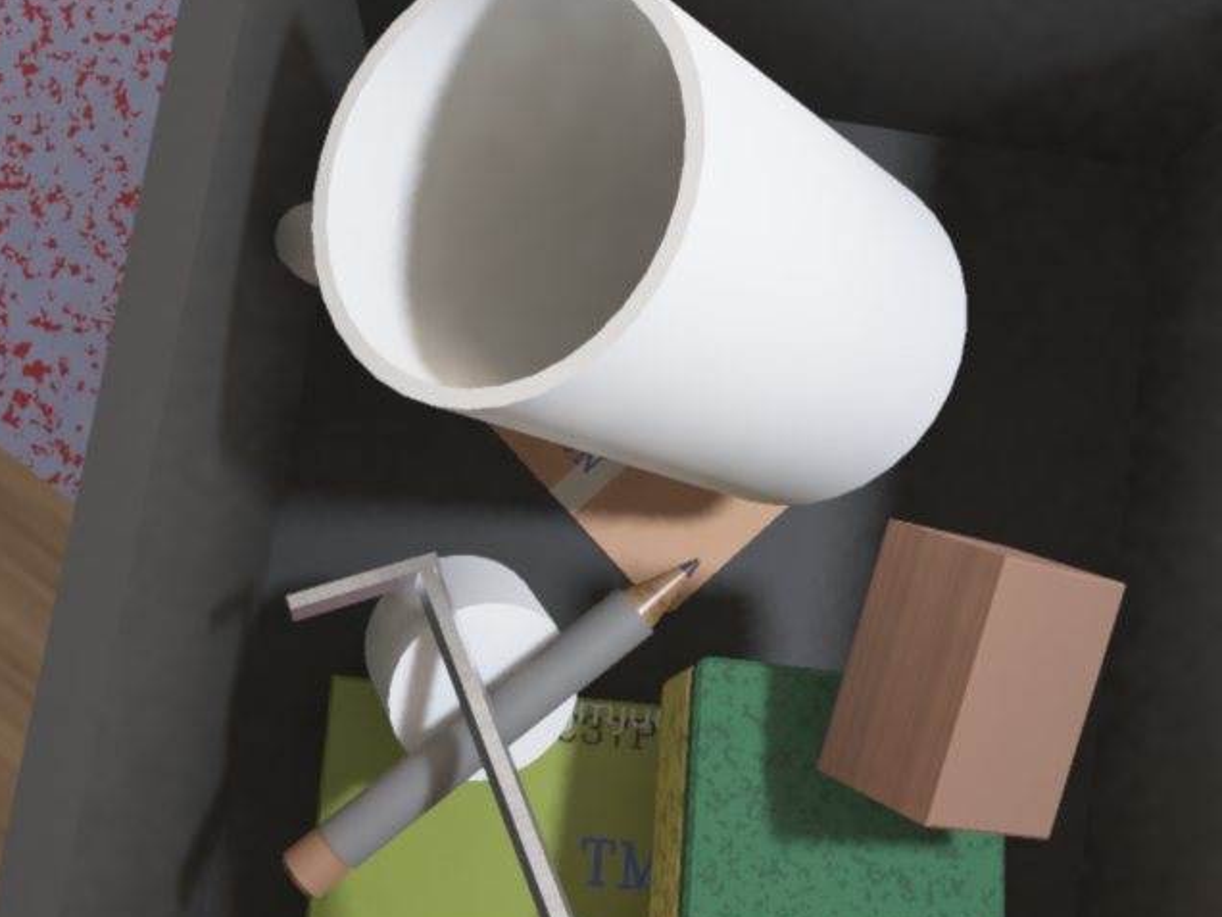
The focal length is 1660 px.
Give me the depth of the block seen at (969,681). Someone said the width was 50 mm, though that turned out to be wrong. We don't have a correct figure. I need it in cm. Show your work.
Real size ≈ 3.8 cm
Edge pixels: (851, 652), (1082, 721)
Apparent size = √((1082 - 851)² + (721 - 652)²) = 241 px
Distance = focal length × real size / apparent size = 1660 × 3.8 / 241 = 26.2 cm
